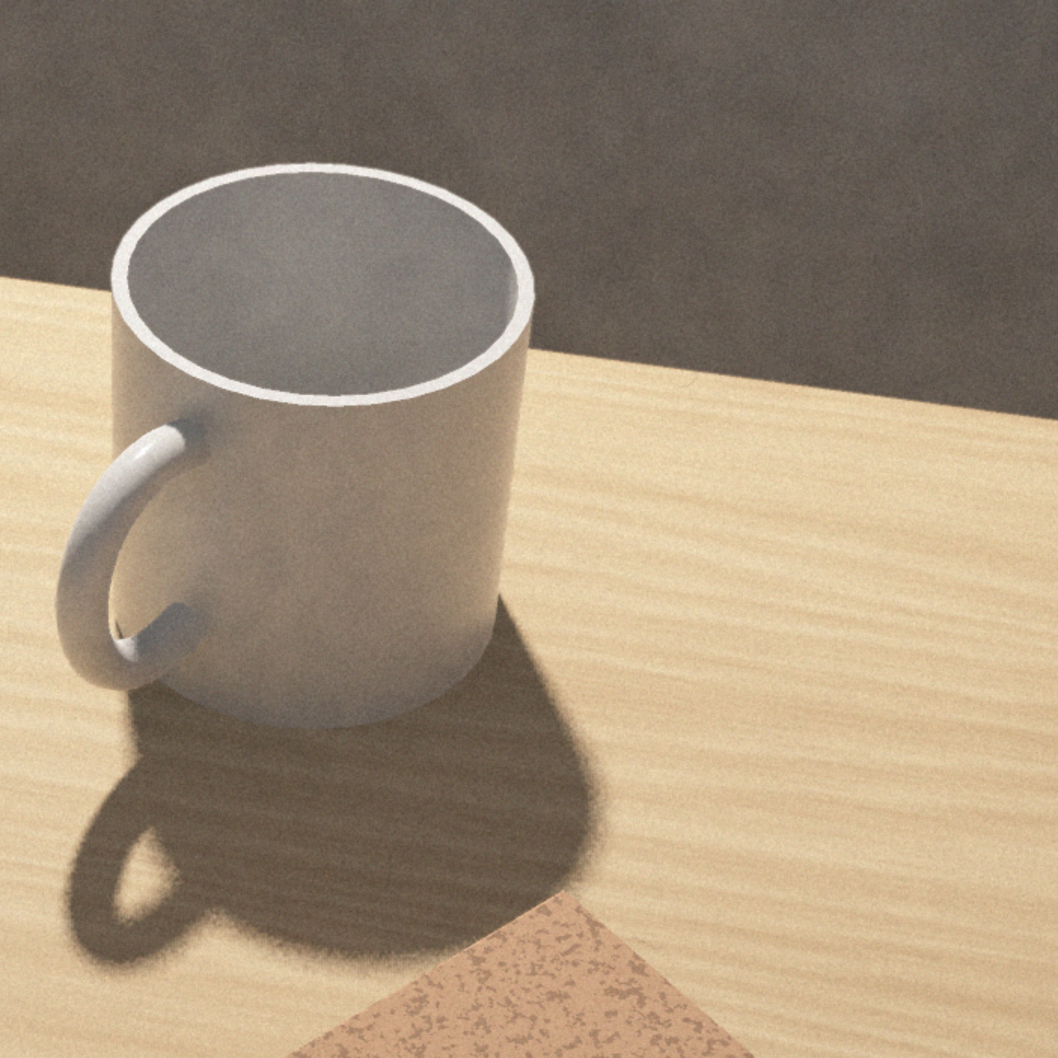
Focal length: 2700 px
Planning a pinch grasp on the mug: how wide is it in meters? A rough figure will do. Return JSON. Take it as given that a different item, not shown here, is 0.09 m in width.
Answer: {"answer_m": 0.08}
